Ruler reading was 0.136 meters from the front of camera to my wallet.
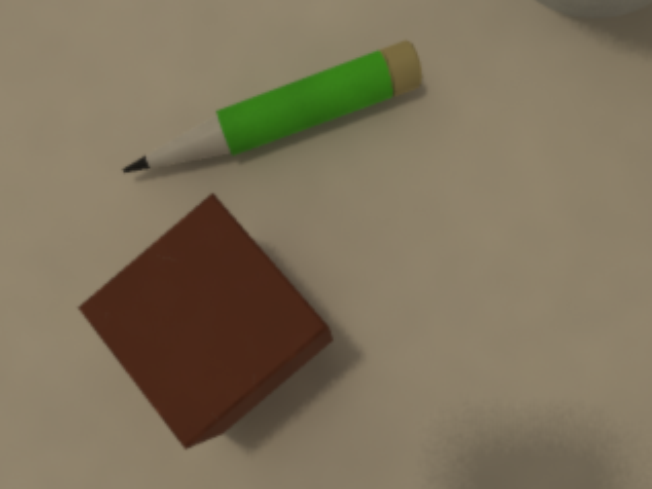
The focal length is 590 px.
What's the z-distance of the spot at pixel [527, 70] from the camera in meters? 0.214 m.
